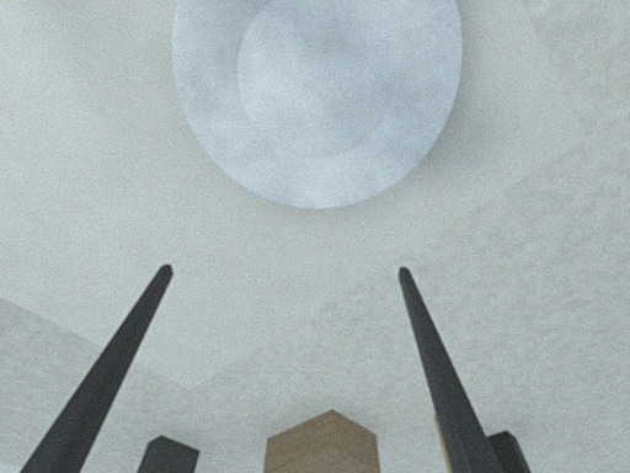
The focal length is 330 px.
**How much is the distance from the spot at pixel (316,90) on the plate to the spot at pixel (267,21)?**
~7.3 cm

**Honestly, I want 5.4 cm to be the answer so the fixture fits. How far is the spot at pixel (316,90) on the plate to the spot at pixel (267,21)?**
~7.3 cm

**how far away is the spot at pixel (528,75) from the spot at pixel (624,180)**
~147.7 cm

